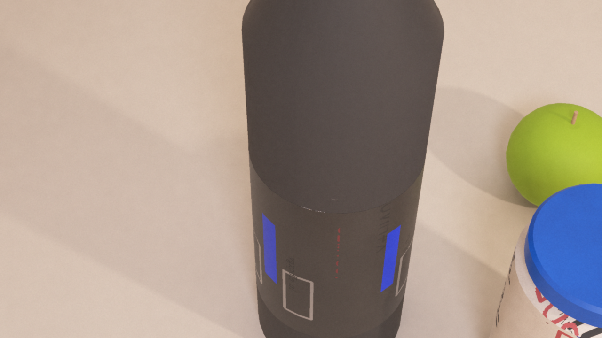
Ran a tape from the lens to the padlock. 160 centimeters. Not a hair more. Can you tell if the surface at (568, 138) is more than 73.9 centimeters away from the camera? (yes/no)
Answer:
no
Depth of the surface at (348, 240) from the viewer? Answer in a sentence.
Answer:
The surface at (348, 240) is at a depth of 48.1 centimeters.
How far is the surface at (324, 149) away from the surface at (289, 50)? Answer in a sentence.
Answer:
As the crow flies, the surface at (324, 149) to the surface at (289, 50) is 5 centimeters.
